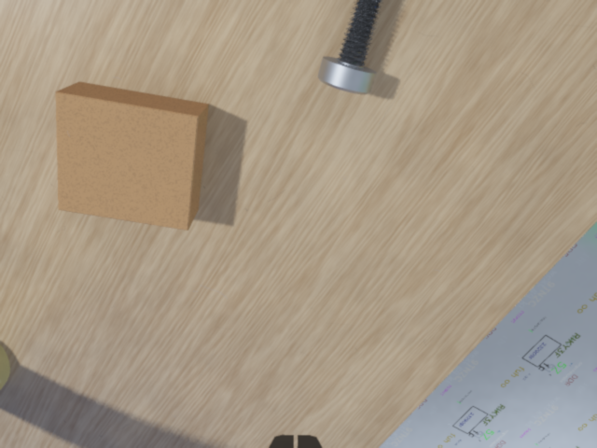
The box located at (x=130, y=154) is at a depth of 360 millimeters.
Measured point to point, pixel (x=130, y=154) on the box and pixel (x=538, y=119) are 294 millimeters apart.
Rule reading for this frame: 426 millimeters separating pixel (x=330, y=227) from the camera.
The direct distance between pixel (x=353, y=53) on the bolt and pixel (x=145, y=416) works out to 391 millimeters.
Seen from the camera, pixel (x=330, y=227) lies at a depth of 426 millimeters.
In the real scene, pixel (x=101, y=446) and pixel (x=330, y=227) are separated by 334 millimeters, point to point.
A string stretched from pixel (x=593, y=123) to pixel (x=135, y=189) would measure 336 millimeters.
